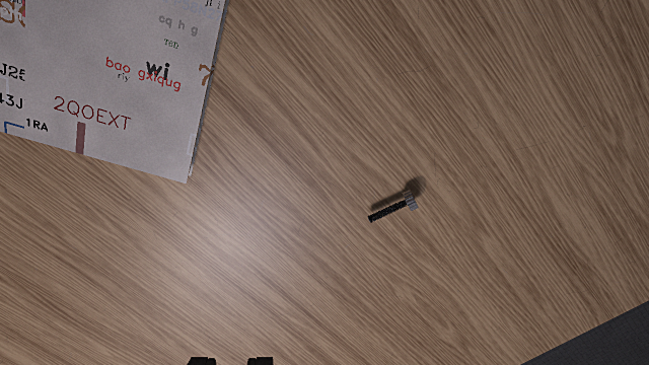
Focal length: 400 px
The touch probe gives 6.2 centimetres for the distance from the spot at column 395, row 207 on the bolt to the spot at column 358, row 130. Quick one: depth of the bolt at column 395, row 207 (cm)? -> Depth: 28.6 centimetres.
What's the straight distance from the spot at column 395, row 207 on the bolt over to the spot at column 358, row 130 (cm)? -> I get 6.2 centimetres.
